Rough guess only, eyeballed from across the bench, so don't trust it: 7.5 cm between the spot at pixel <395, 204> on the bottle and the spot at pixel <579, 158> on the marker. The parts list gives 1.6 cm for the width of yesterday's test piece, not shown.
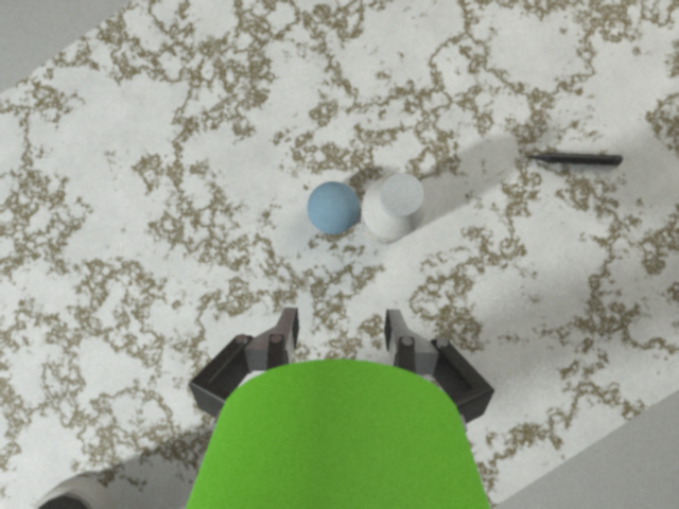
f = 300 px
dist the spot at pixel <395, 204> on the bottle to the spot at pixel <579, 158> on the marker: 26.4 cm
